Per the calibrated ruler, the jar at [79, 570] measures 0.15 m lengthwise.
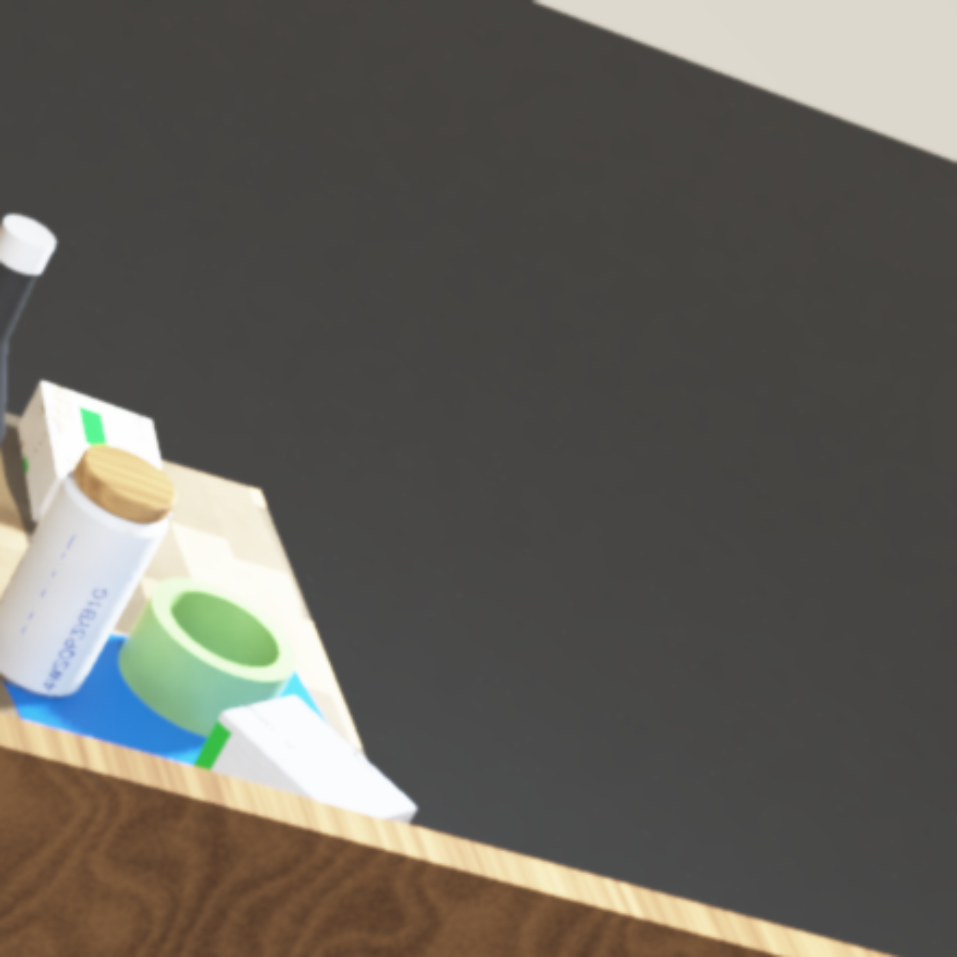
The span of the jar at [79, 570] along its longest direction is 0.15 m.
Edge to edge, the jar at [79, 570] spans 0.06 m.
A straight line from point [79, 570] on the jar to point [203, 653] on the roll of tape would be 0.12 m long.
